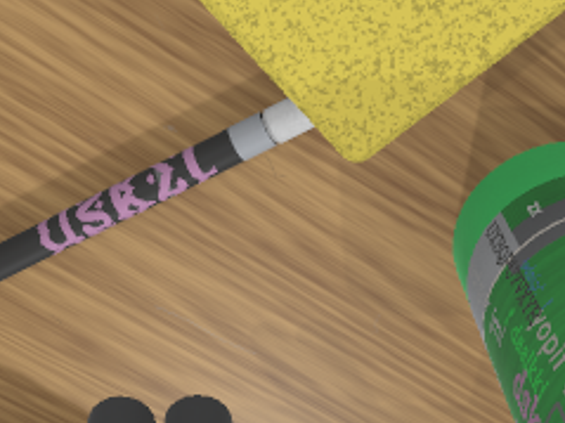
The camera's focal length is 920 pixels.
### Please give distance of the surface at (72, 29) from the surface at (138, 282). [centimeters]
~6 centimetres.

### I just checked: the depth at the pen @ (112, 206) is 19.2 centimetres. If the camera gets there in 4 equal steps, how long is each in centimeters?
4.8 centimetres.

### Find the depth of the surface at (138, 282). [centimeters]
~21 centimetres.

